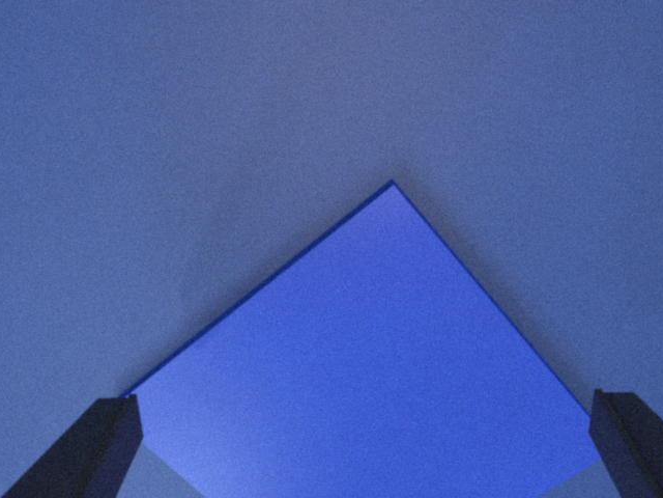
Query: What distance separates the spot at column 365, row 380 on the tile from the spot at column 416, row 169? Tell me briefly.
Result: Roughly 49 mm in a straight line.
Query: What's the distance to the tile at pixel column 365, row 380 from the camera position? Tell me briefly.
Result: About 152 mm.
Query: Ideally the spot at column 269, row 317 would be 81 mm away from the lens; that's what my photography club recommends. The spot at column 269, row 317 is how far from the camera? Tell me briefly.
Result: About 146 mm.
